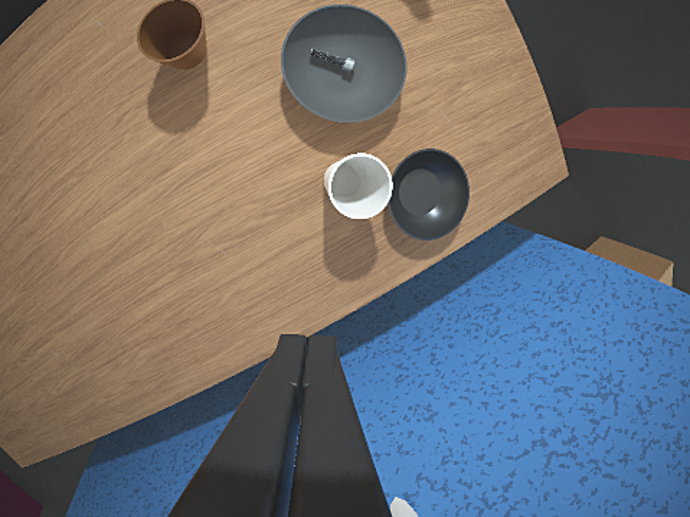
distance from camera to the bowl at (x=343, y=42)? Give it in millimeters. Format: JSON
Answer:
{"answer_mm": 389}
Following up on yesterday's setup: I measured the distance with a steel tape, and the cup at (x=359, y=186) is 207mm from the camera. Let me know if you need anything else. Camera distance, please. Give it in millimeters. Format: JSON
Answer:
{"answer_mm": 207}
